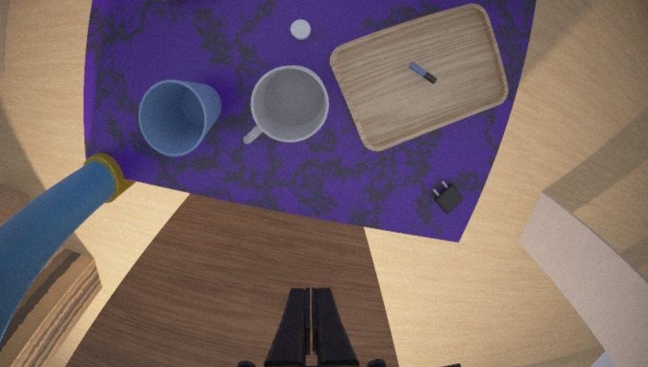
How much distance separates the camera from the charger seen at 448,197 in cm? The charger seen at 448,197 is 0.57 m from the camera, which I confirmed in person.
57 cm
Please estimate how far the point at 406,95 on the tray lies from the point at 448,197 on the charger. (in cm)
22.4 cm
